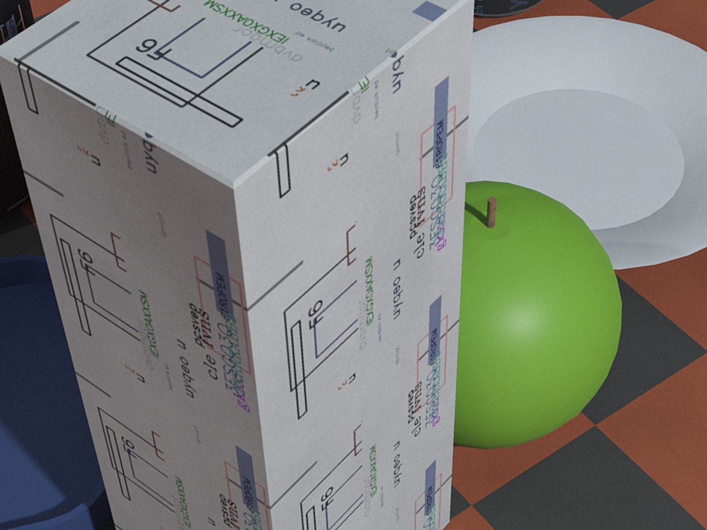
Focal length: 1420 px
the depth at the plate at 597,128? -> 54.1 cm
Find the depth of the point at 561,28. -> 56.6 cm
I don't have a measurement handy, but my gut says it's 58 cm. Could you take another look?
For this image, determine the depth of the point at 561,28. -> 56.6 cm
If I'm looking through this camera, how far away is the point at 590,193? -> 51.6 cm
